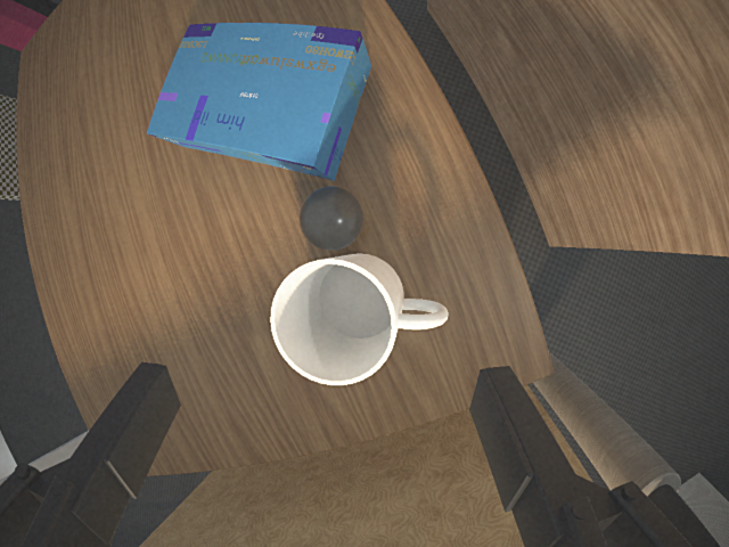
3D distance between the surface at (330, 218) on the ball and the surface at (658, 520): 27 cm
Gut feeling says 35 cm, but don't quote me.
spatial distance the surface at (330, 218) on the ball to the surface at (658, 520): 27 cm
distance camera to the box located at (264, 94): 26 cm
